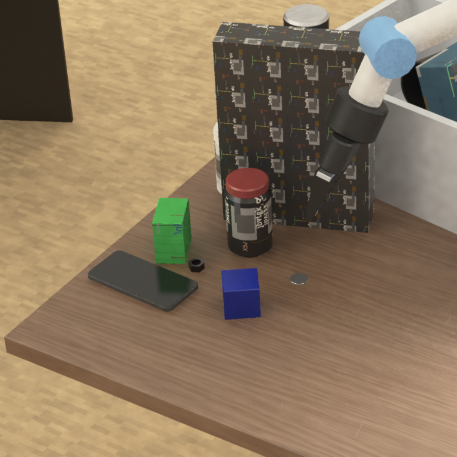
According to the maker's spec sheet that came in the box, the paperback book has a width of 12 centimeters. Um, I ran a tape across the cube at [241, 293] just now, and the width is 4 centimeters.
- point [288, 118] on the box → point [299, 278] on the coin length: 19 centimeters.
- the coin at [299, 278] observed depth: 177 centimeters.
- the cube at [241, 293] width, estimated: 4 centimeters.
